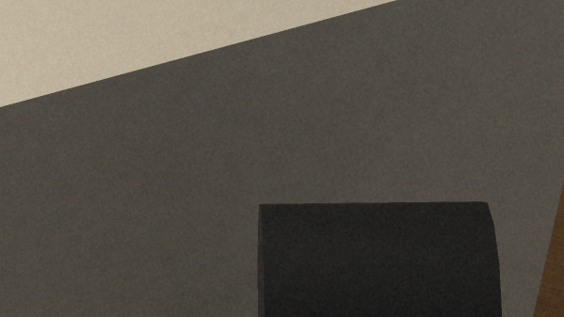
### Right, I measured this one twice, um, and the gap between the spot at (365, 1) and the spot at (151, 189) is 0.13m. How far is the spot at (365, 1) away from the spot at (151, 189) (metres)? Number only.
0.13

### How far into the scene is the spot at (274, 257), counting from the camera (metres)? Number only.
0.66

